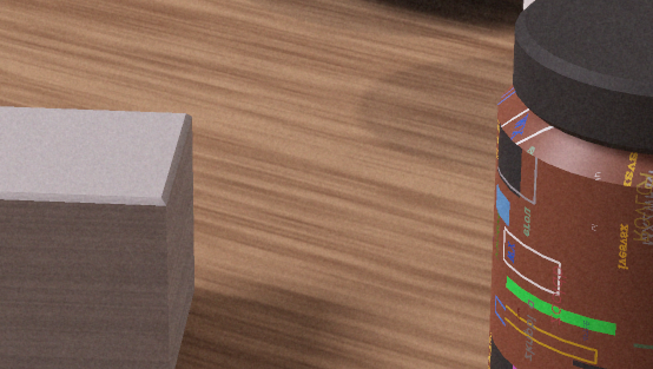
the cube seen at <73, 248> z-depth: 63.5 centimetres
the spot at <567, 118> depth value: 53.3 centimetres
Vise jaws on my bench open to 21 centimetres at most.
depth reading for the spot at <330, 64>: 83.1 centimetres
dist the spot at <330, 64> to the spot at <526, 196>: 29.1 centimetres
